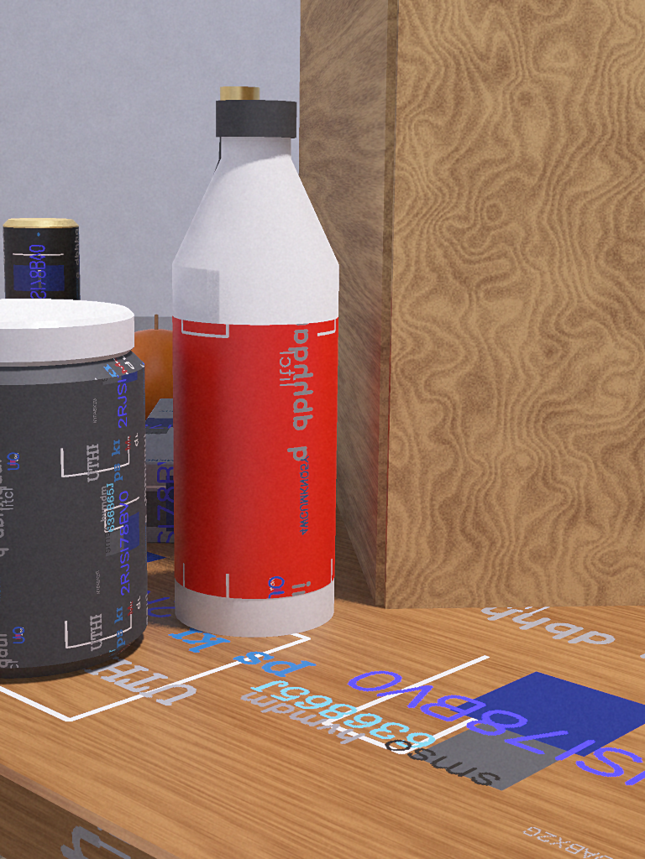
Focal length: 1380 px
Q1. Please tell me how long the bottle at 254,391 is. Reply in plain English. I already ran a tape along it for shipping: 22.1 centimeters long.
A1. 22.1 centimeters.

